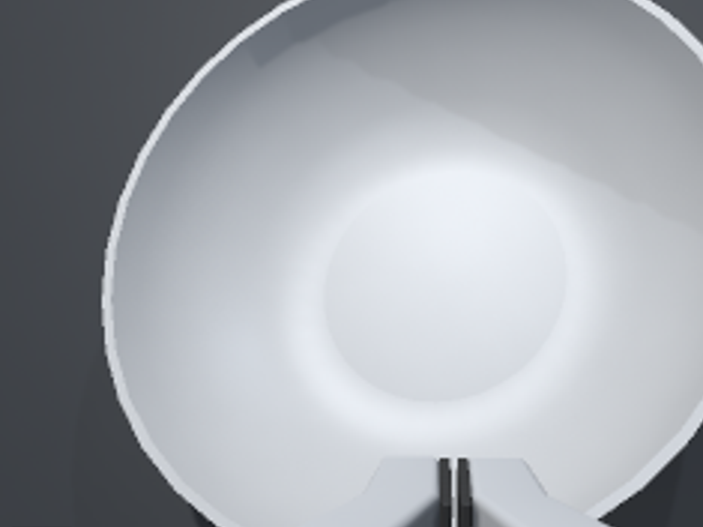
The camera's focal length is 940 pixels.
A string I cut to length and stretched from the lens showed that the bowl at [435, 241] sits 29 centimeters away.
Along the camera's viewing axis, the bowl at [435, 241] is 29 centimeters out.
